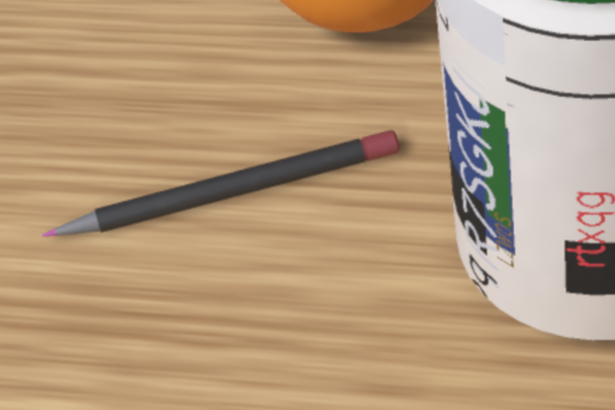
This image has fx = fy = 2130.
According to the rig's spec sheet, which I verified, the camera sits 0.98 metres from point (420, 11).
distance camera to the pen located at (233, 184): 0.93 metres
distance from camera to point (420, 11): 0.98 metres
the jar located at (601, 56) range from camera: 0.74 metres
